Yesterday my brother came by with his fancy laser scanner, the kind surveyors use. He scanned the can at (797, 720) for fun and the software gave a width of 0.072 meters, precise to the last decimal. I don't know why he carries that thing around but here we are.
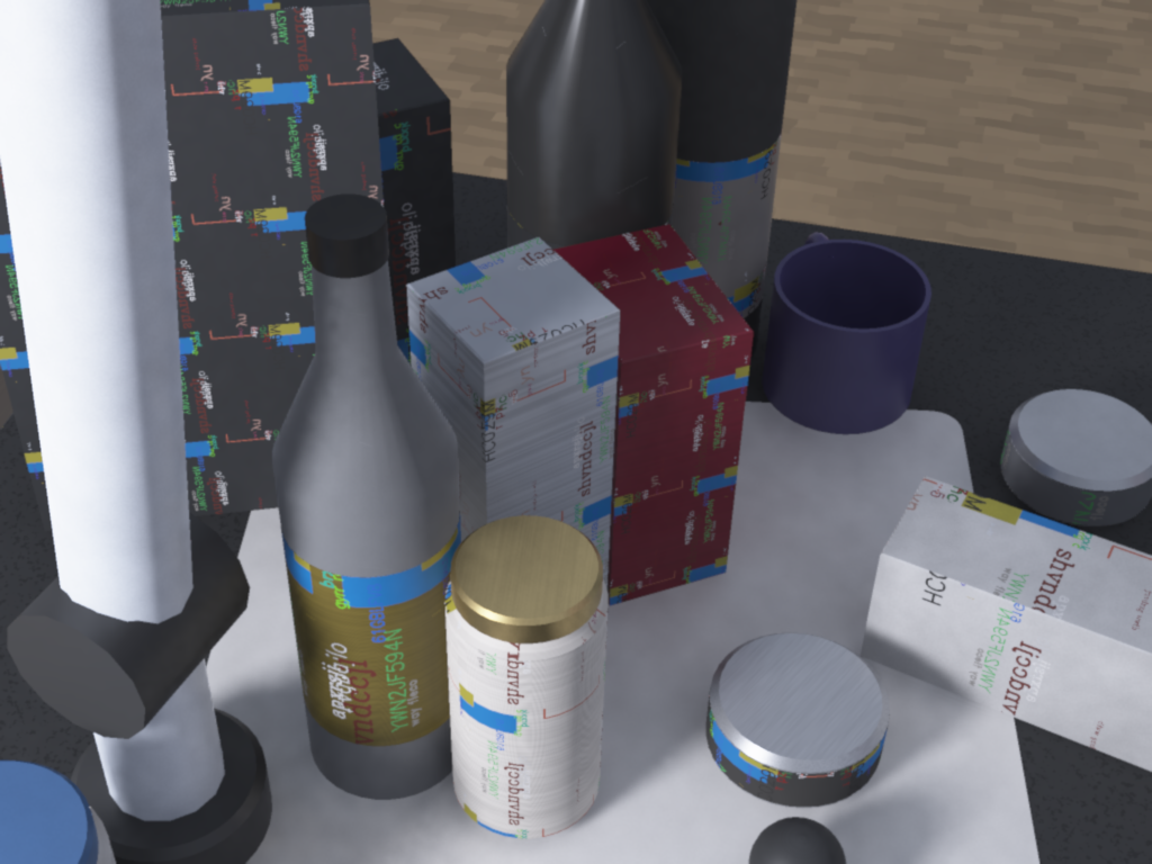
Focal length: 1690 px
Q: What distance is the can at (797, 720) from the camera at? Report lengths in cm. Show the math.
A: True span = 7.2 cm (from the question)
Edge pixels: (709, 703), (884, 738)
Span in the image = √((884 − 709)² + (738 − 703)²) = 178 px
Distance = focal length × true span / span in the image = 1690 × 7.2 / 178 = 68.4 cm
